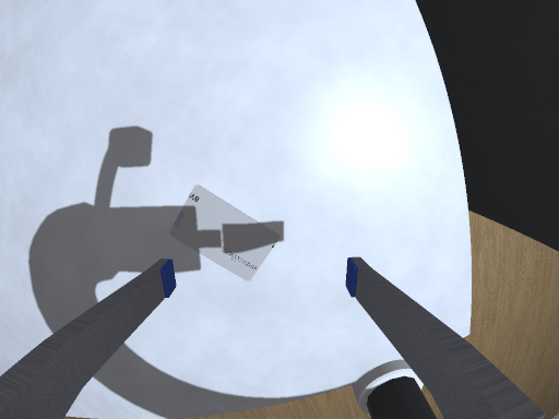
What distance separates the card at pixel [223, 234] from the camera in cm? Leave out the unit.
24.9
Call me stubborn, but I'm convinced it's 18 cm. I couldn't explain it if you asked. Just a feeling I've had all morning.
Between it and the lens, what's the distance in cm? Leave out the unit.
24.9
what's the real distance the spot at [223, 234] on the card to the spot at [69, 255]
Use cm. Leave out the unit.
17.6
